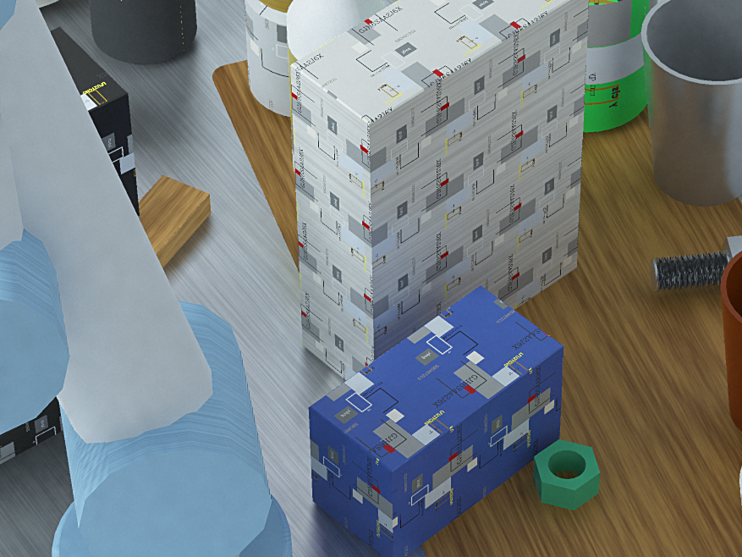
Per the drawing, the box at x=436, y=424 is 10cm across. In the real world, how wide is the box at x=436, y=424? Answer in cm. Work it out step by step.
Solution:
True span ~ 10.0 cm (from the question)
Answer: 10.0 cm
